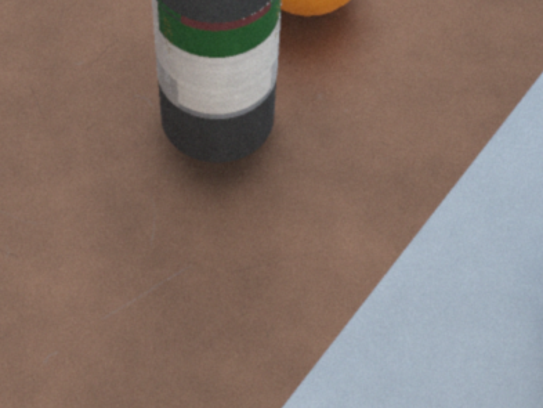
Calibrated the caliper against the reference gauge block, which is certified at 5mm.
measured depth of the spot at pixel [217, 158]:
674mm
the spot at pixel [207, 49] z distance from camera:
595mm
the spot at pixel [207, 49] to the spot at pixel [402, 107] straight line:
144mm
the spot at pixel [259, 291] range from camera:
640mm
